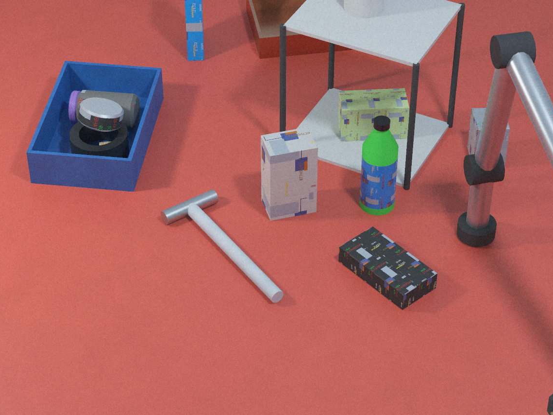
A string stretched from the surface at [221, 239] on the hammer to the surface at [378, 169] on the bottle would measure 0.31 metres.
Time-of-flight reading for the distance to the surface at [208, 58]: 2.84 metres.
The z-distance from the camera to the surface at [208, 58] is 2.84 metres.
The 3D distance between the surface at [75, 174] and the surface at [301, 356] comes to 0.58 metres.
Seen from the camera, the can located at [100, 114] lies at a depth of 2.53 metres.
